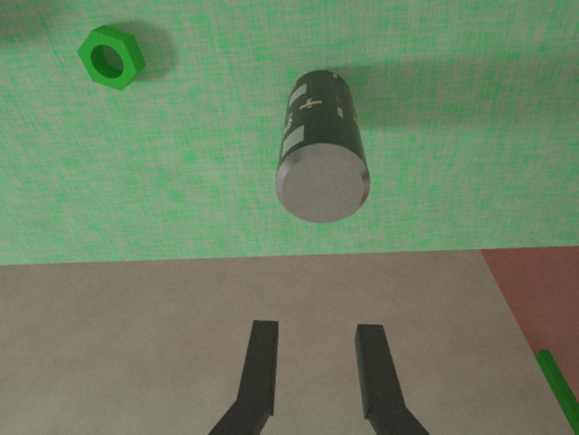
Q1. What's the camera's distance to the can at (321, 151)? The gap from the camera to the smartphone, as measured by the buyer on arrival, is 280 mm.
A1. 184 mm

